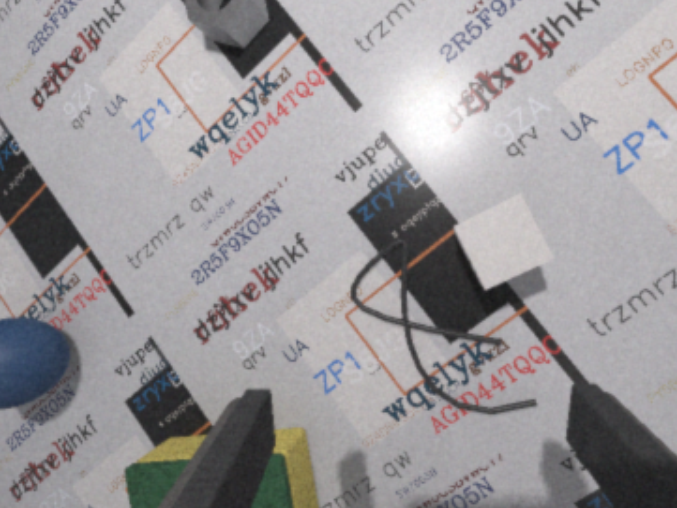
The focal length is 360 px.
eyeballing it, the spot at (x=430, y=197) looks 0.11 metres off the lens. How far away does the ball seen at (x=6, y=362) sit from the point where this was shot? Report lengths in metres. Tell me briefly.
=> Depth: 0.23 metres.
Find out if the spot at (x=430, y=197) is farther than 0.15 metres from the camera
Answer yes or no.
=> Yes
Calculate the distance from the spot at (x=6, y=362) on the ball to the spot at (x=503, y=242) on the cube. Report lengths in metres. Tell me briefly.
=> Just about 0.28 metres.
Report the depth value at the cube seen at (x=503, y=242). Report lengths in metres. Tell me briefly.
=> Approximately 0.15 metres.
